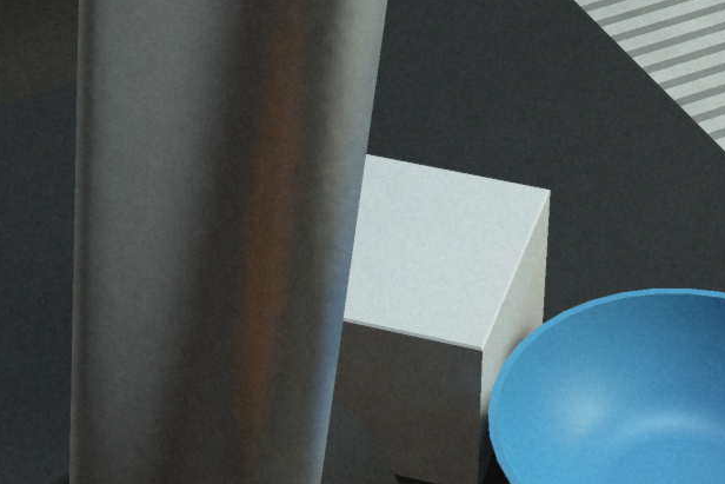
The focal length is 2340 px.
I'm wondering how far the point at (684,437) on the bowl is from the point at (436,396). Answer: 10.1 centimeters
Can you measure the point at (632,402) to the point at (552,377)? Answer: 3.4 centimeters
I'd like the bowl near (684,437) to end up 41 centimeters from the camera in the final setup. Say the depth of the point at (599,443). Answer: 85 centimeters
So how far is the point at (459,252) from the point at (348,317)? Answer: 5.2 centimeters
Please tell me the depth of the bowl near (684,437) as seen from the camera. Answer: 85.2 centimeters
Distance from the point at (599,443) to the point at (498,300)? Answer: 7.6 centimeters
